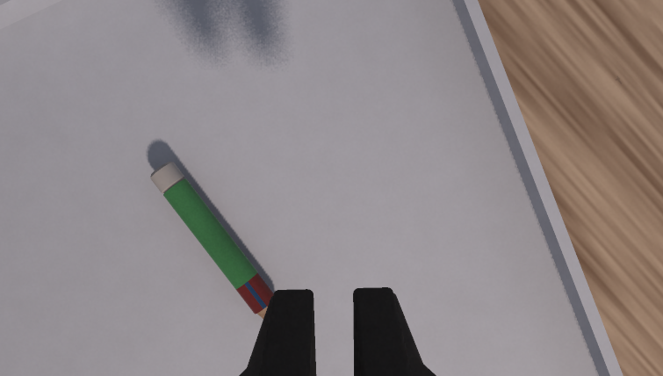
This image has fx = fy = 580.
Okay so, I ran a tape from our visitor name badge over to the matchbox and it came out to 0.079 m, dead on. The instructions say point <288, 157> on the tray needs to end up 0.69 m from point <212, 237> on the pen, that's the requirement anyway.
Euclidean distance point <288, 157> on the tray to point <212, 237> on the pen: 0.04 m.
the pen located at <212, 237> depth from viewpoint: 0.208 m.
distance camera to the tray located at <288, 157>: 0.212 m.
